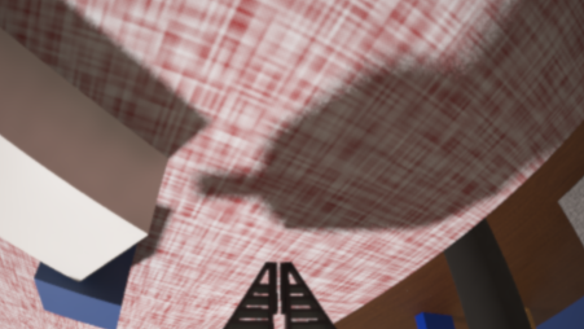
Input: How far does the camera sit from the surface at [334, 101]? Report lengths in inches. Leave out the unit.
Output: 3.9
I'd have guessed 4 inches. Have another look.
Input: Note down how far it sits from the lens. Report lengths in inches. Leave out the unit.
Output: 3.9
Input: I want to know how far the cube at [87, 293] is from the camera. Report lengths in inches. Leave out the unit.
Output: 3.9
